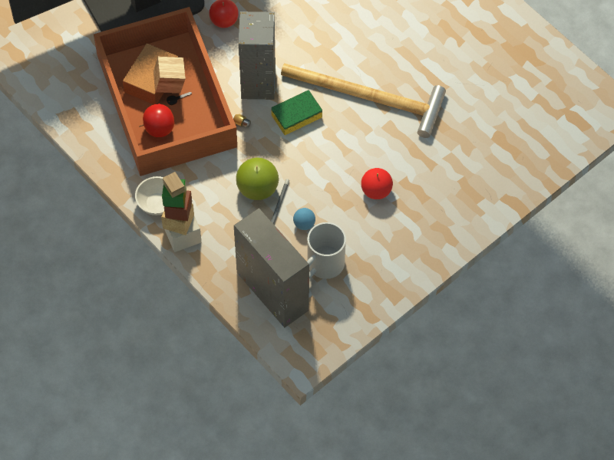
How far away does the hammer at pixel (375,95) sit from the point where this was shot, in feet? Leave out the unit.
11.8
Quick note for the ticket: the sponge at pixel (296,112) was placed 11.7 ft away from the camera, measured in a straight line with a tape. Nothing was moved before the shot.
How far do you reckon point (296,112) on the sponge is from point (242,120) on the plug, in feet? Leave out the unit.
0.4
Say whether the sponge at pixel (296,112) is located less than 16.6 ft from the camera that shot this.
yes
